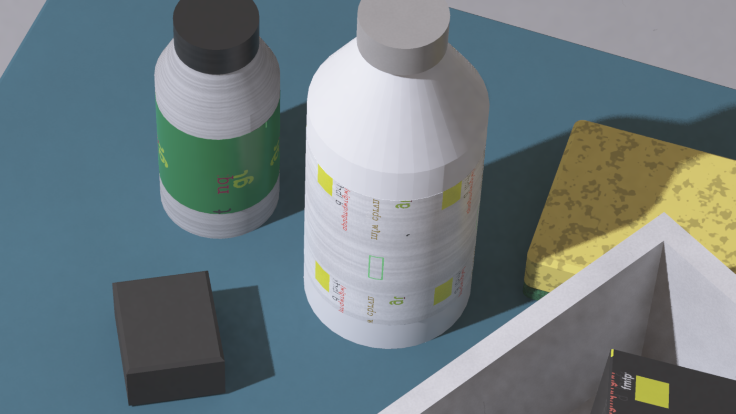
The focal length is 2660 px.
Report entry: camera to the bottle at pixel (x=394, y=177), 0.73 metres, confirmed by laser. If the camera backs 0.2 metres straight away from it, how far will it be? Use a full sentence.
That would be 0.93 metres.
